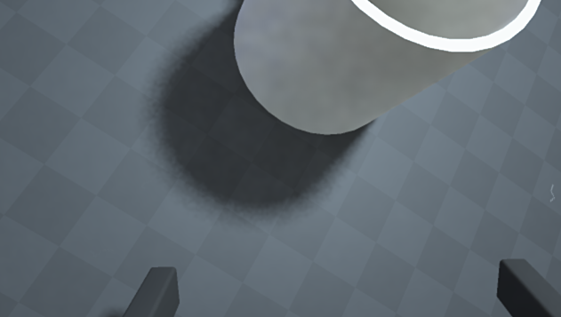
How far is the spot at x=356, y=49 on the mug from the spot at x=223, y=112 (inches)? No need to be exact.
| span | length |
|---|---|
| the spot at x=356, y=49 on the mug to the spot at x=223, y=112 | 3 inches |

3 inches

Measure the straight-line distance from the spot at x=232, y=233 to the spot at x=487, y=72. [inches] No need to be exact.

6 inches

